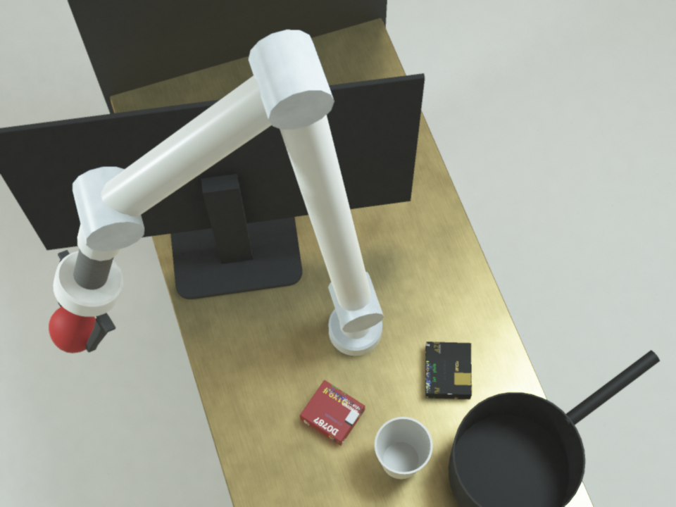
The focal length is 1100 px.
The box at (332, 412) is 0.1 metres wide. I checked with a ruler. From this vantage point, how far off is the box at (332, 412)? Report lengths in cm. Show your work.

Real size = 10.0 cm (from the question)
Opposite edges: (311, 398), (353, 426)
Size in the image = sqrt((353 - 311)**2 + (426 - 398)**2) = 50 px
Distance from the camera = focal length * real size / size in the image = 1100 * 10.0 / 50 = 220.0 cm
